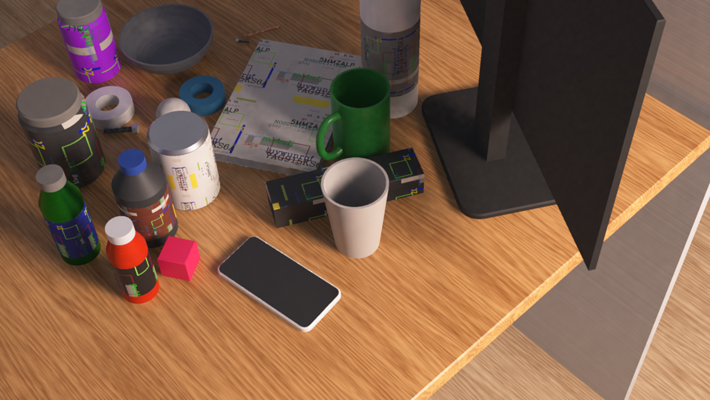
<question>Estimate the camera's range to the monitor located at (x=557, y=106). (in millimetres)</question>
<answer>998 mm</answer>
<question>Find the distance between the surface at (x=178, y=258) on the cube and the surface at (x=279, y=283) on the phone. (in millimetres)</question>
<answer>120 mm</answer>
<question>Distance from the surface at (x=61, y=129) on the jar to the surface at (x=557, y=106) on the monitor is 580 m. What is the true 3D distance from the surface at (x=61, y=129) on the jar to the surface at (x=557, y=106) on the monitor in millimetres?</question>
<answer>Roughly 580 mm. The 580 m figure must have the wrong number or unit.</answer>
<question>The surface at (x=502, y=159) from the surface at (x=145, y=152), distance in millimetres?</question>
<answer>469 mm</answer>
